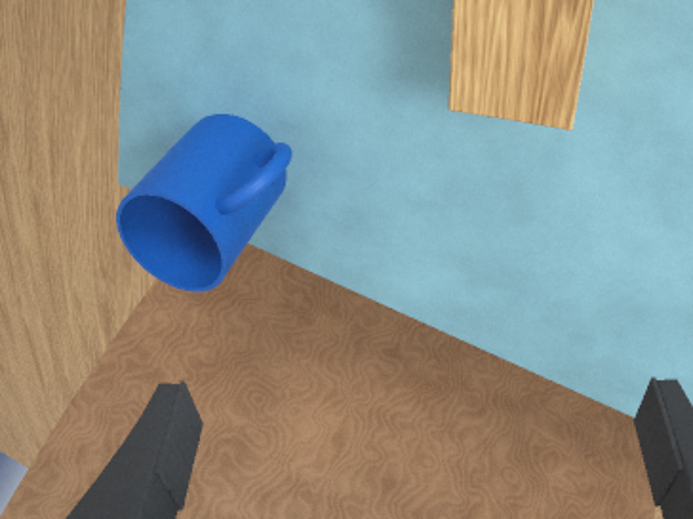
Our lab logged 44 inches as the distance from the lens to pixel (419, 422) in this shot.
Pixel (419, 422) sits 44 inches from the camera.
